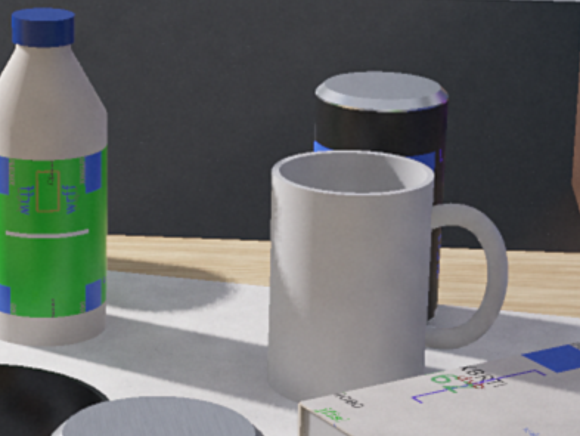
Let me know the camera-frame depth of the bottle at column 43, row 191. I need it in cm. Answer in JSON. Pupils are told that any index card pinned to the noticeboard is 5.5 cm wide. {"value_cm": 102.5}
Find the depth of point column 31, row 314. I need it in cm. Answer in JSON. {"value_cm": 104.3}
